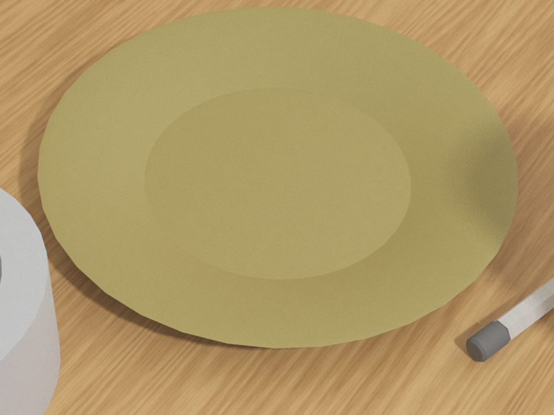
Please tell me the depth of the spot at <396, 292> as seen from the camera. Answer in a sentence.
The range from the camera to the spot at <396, 292> is 472mm.
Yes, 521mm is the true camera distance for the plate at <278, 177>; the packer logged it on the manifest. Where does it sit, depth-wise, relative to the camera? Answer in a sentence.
The depth of the plate at <278, 177> is 521mm.
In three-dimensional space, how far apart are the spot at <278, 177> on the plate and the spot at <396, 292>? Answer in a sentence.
The segment joining the spot at <278, 177> on the plate and the spot at <396, 292> has a length of 78mm.
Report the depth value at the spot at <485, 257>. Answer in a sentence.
The camera is separated from the spot at <485, 257> by 480mm.
